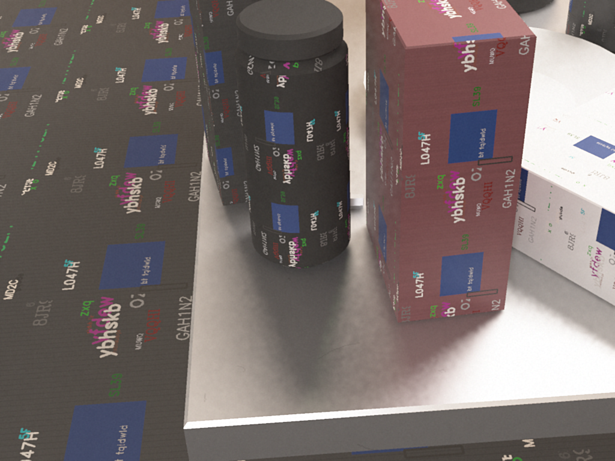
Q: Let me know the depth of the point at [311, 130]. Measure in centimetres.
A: 46.8
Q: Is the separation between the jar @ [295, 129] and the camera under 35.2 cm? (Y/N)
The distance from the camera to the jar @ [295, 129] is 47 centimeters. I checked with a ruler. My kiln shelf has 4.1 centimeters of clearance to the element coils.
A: N
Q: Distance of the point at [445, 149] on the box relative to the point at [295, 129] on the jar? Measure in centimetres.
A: 8.5
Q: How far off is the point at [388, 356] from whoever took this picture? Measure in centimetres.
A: 46.9
